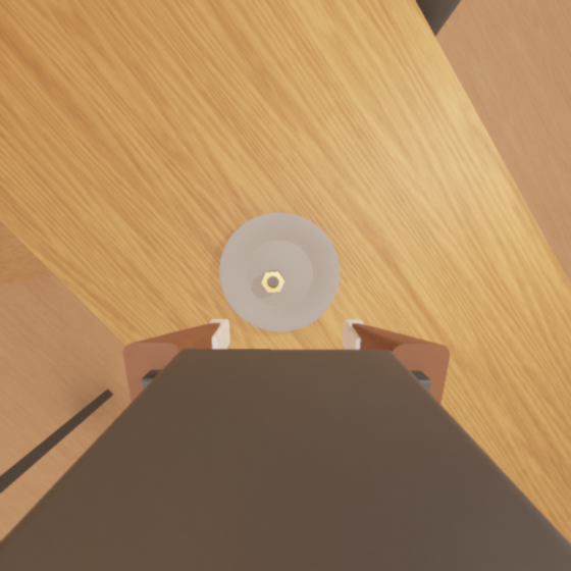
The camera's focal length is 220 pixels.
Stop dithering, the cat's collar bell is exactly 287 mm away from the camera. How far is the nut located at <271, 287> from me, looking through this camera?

424 mm

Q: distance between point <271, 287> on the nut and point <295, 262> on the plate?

67 mm

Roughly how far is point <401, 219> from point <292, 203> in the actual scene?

205 mm

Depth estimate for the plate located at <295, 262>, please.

422 mm

